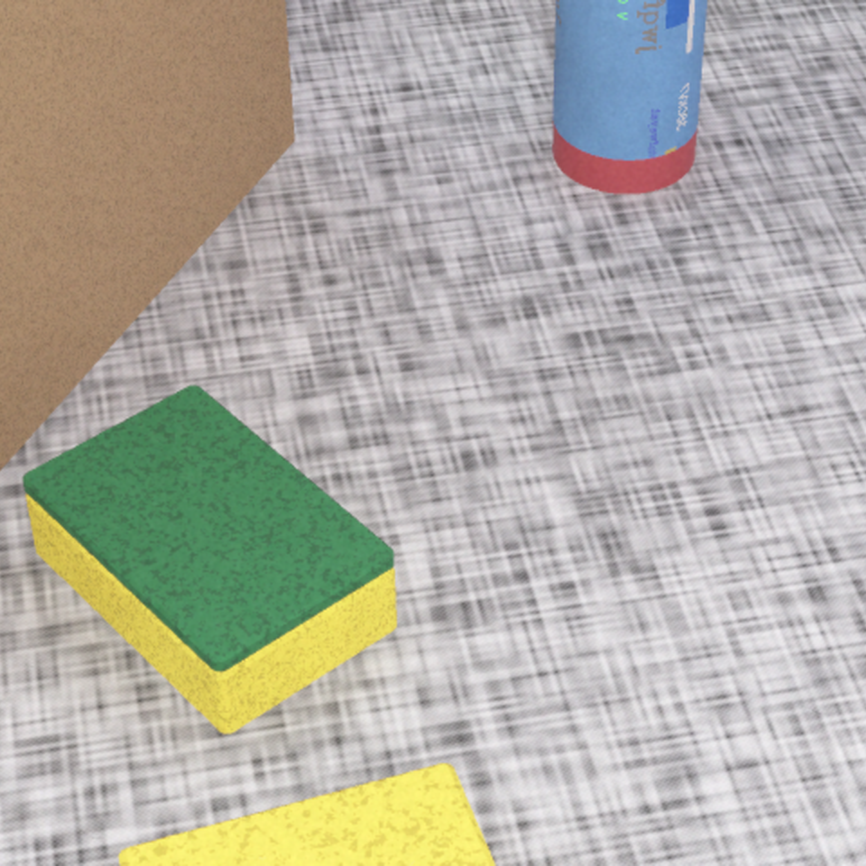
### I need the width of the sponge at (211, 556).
2.7 inches, roughly.

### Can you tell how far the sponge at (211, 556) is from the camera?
It's roughly 25.2 inches from the lens.

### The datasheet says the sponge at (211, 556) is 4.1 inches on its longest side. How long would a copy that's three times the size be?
It works out to 12.3 inches.

